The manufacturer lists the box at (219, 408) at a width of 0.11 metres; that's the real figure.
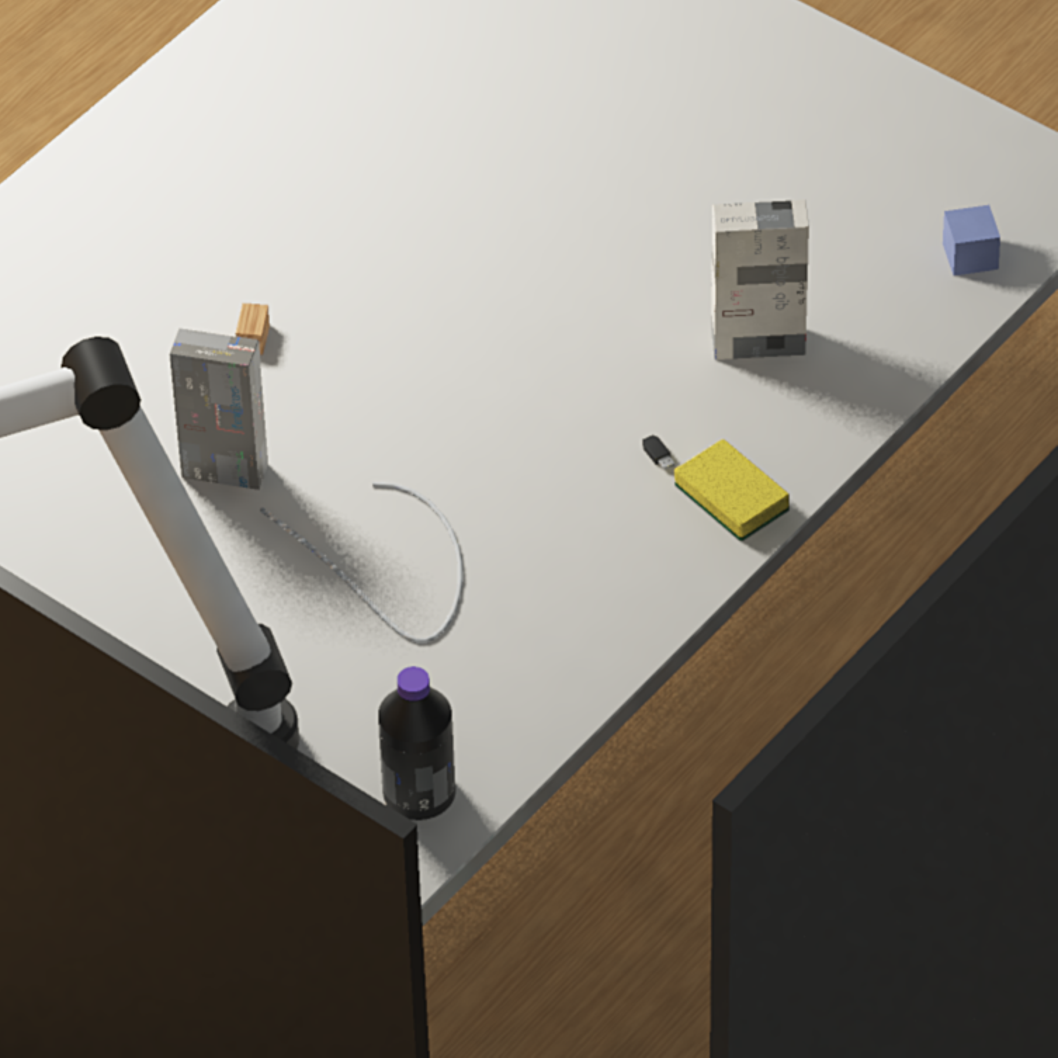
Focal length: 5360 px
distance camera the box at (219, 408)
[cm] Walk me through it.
Real size: about 11.0 cm (from the question)
Opposite edges: (175, 412), (263, 405)
Size in the image = sqrt((263 - 175)^2 + (412 - 405)^2) = 88 px
Depth = focal length * real size / size in the image = 5360 * 11.0 / 88 = 670.0 cm
